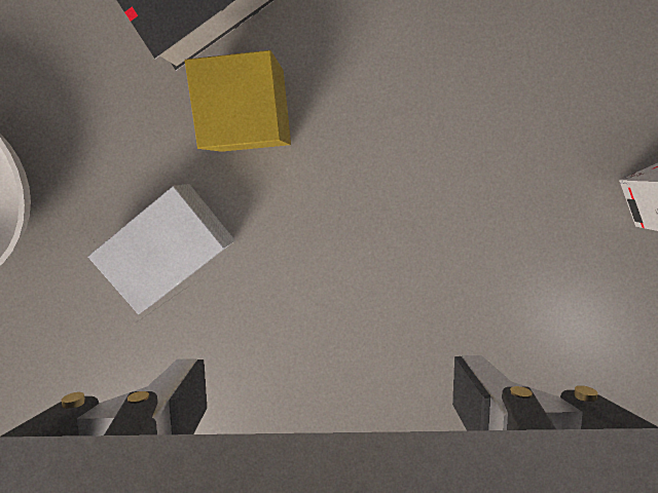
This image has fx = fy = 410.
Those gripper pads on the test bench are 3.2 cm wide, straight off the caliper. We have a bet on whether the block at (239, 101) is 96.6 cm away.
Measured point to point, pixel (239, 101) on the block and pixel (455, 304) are 17.2 cm apart.
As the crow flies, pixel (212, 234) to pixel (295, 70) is 10.4 cm.
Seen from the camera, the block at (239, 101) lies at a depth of 19.5 cm.
